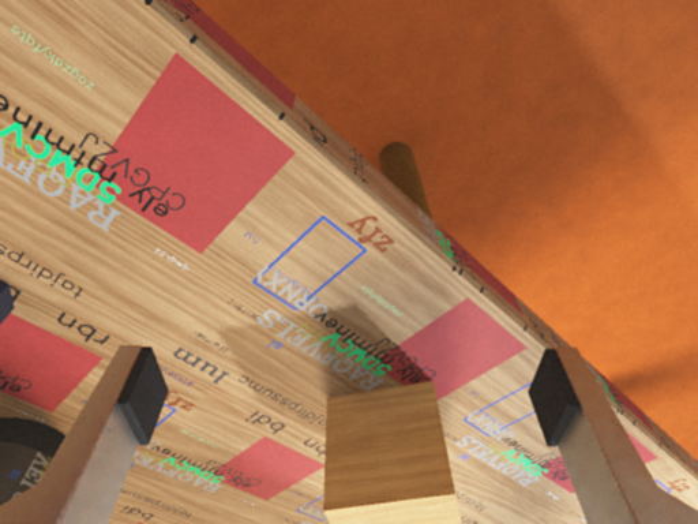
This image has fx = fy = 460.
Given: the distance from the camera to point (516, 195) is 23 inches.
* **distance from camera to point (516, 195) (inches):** 23
